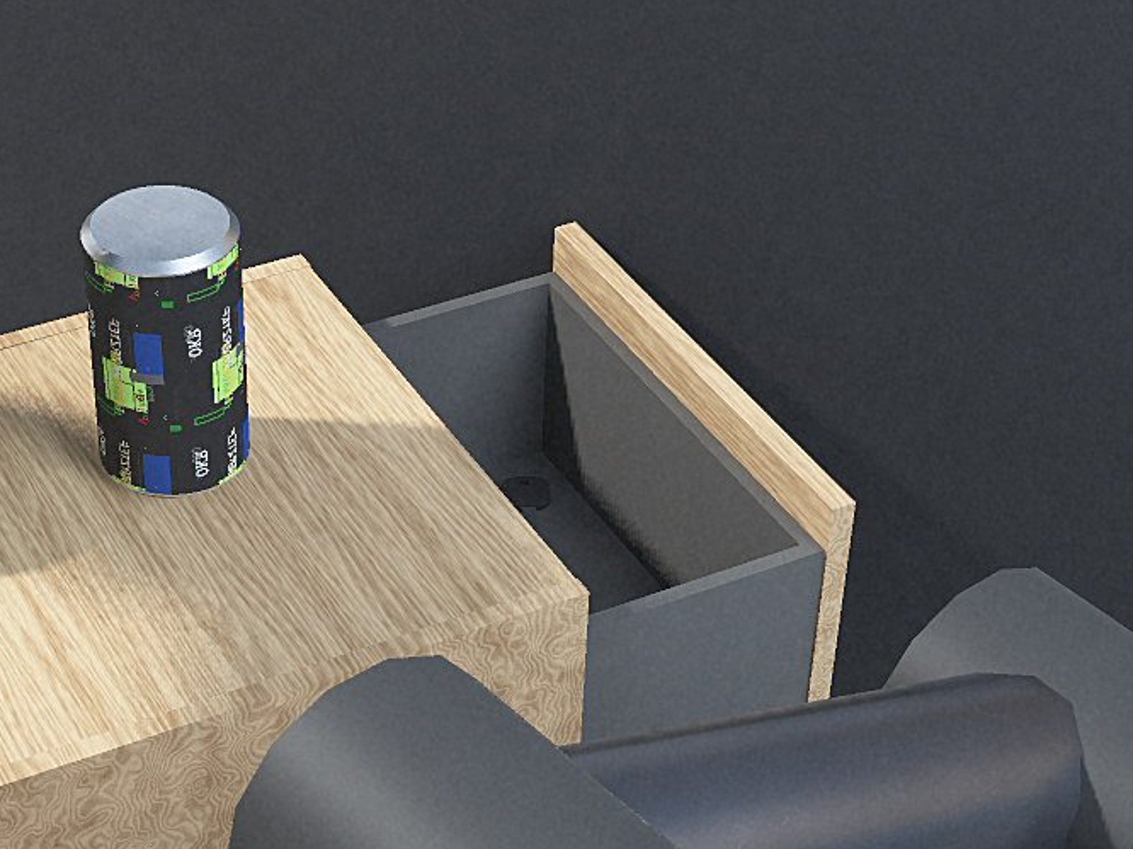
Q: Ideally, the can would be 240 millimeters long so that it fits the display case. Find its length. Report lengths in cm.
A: 13.4
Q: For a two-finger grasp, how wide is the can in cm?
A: 6.4
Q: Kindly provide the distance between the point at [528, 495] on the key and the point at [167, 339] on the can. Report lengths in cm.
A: 33.6
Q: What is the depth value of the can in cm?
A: 116.1
